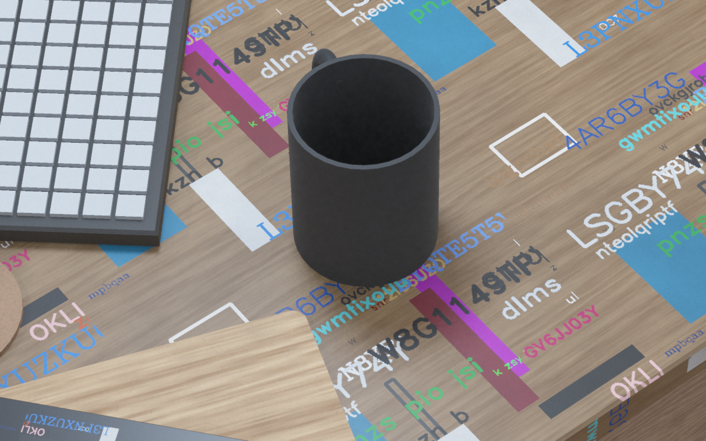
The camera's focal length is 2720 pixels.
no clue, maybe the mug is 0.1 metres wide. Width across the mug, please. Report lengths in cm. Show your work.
Depth ≈ 150.8 cm
Opposite edges: (289, 167), (439, 169)
Size in pixels = √((439 − 289)² + (169 − 167)²) = 150 px
Real size = depth × size in pixels / focal length = 150.8 × 150 / 2720 = 8.3 cm
